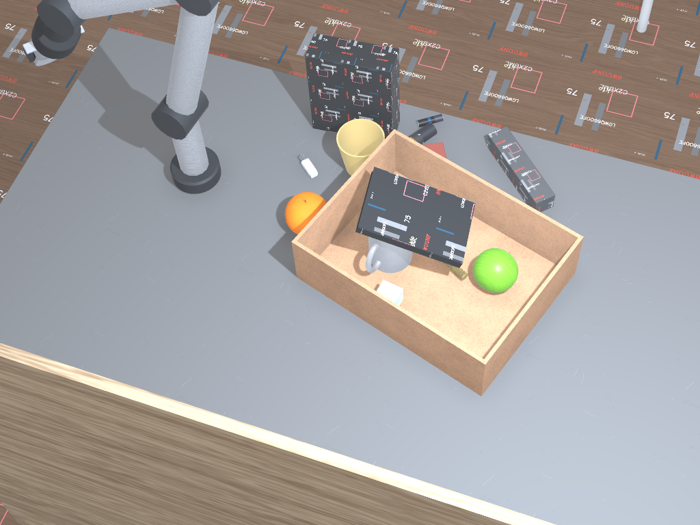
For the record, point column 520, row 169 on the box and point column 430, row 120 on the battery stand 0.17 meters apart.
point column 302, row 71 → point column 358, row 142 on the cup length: 0.97 meters
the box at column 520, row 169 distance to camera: 1.72 meters
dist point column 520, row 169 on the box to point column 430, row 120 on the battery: 0.17 meters
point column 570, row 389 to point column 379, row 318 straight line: 0.27 meters
